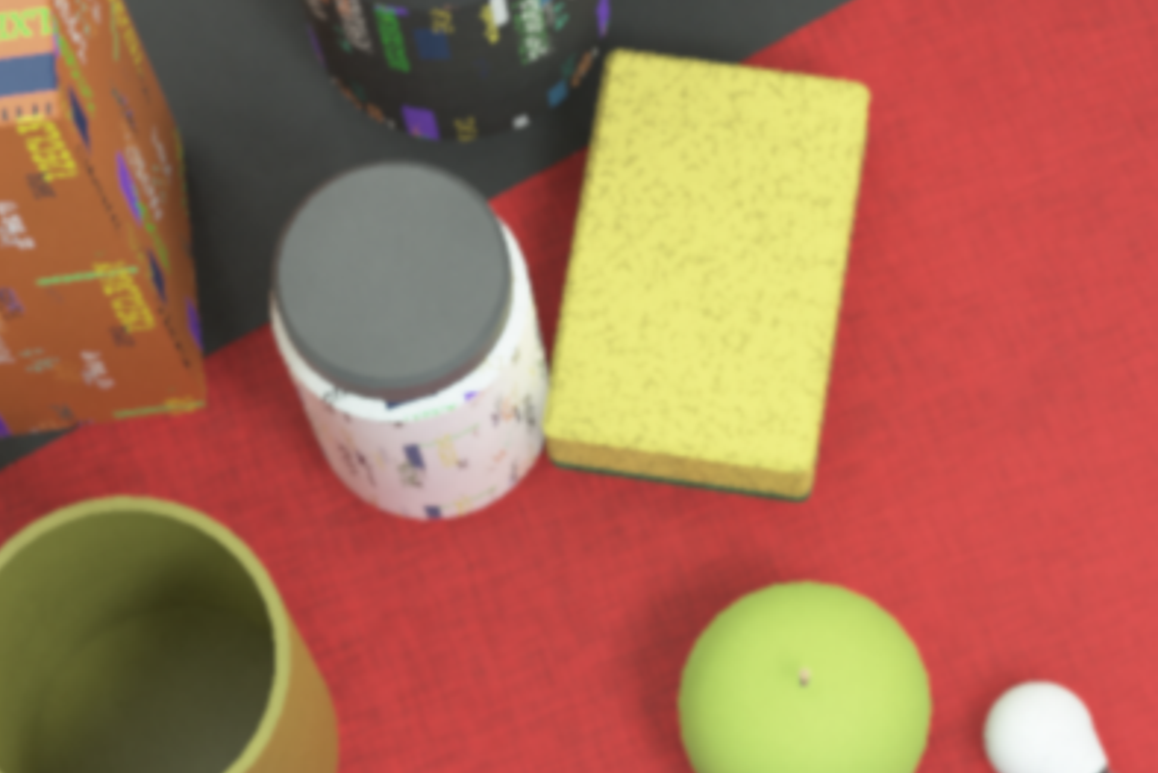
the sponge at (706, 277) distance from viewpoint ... 100.9 centimetres
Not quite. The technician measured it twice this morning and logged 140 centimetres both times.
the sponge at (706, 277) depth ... 140 centimetres
